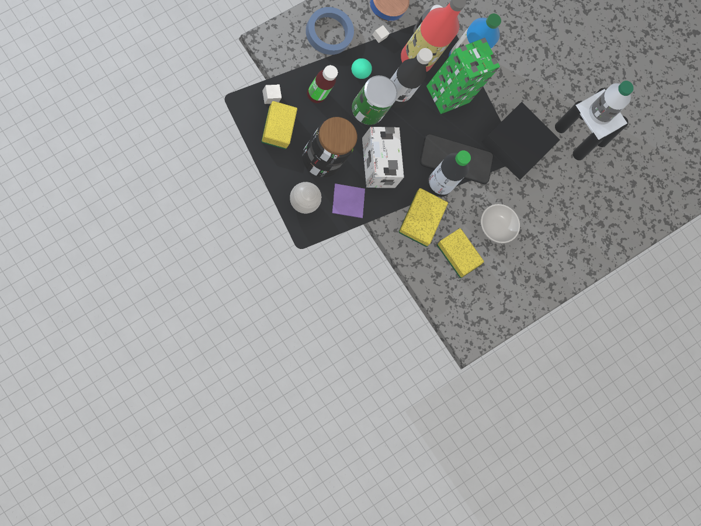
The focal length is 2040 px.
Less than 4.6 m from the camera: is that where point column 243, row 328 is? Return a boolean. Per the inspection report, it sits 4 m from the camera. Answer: True
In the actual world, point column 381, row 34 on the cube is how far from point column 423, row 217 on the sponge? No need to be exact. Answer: 0.3 m
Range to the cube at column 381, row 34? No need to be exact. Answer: 3.6 m
